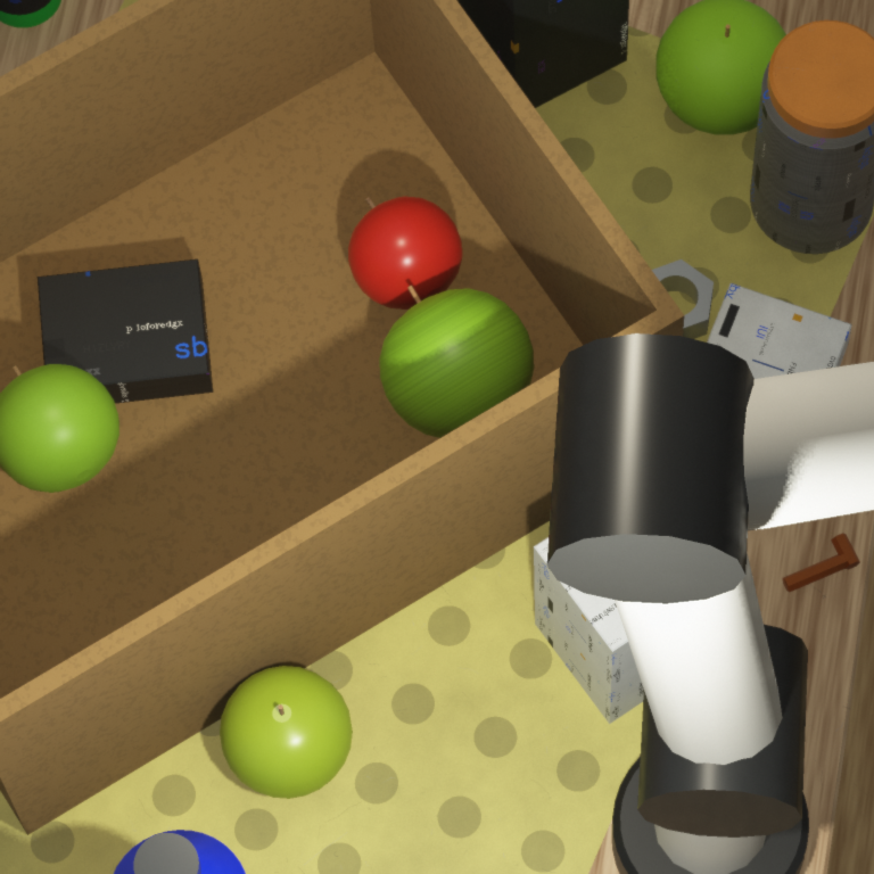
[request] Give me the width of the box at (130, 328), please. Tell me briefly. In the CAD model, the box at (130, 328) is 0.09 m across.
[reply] 0.09 m
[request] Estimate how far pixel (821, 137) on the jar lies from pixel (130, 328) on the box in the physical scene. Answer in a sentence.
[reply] It comes to 0.39 m.
